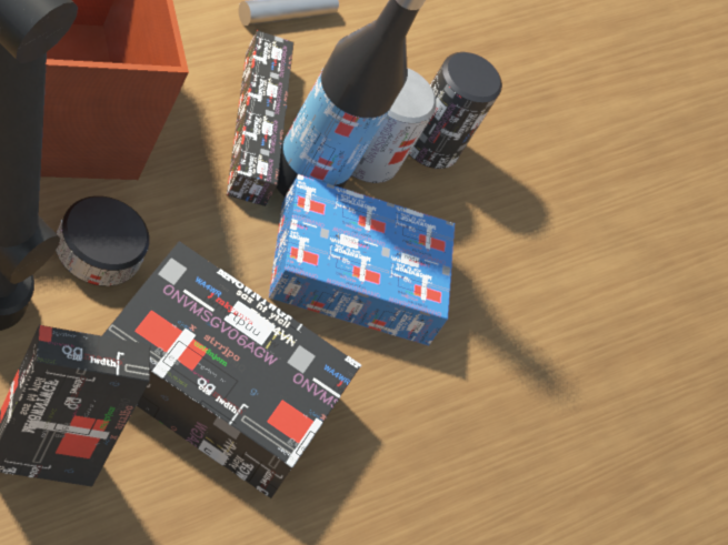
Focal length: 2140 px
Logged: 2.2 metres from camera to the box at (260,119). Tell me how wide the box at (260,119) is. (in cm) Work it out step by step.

Distance ≈ 220.0 cm (your figure)
Opposite edges: (238, 115), (283, 121)
Apparent span = √((283 − 238)² + (121 − 115)²) = 45 px
Real span = distance × apparent span ÷ focal length = 220.0 × 45 ÷ 2140 = 4.6 cm
